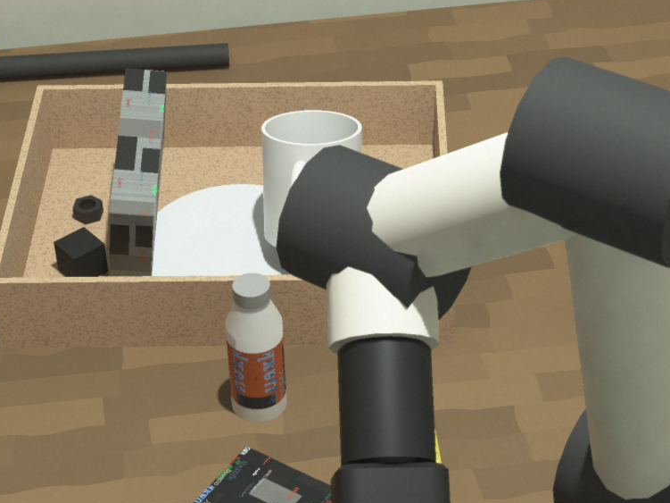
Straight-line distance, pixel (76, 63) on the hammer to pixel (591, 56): 553 millimeters.
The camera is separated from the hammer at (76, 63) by 1833 millimeters.
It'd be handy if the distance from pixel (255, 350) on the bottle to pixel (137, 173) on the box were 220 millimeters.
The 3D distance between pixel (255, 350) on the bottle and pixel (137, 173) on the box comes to 224 millimeters.
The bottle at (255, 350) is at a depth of 1390 millimeters.
